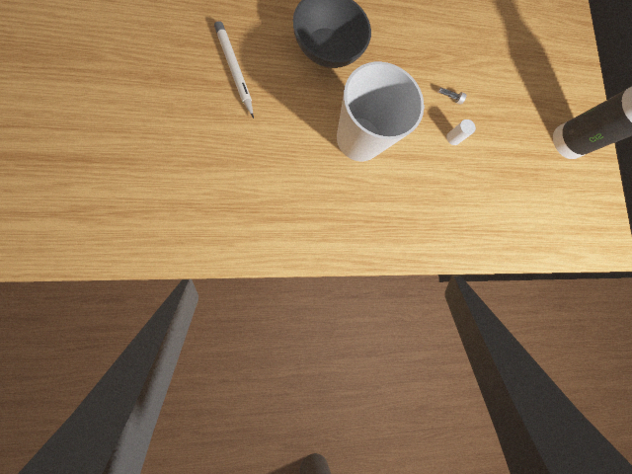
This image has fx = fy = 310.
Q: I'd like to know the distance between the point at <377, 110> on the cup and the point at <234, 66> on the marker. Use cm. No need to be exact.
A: around 19 cm
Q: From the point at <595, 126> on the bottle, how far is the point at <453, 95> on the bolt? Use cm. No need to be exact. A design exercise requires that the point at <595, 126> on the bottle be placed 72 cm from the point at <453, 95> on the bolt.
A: around 18 cm
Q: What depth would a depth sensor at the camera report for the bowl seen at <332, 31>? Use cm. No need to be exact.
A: around 42 cm
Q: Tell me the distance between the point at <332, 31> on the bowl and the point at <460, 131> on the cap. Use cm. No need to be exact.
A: around 22 cm
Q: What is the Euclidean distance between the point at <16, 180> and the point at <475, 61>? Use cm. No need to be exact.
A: around 61 cm
